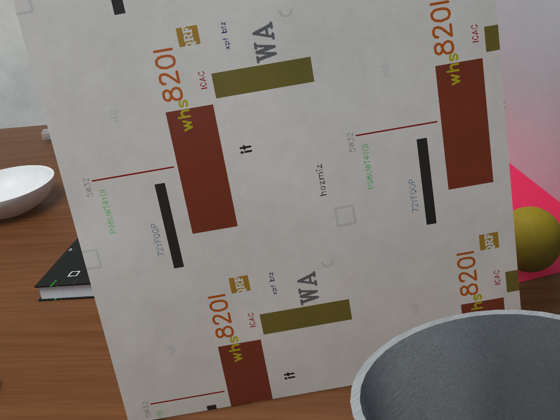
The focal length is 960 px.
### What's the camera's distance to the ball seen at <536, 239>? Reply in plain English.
The camera is 0.561m from the ball seen at <536, 239>.

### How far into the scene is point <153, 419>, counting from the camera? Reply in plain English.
Its depth is about 0.507m.

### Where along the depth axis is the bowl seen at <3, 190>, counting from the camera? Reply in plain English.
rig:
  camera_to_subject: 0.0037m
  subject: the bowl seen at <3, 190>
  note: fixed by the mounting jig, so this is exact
That 0.0037m doesn't fit this picture. I'd estimate 0.871m.

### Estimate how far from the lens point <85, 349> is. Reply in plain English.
Depth: 0.591m.

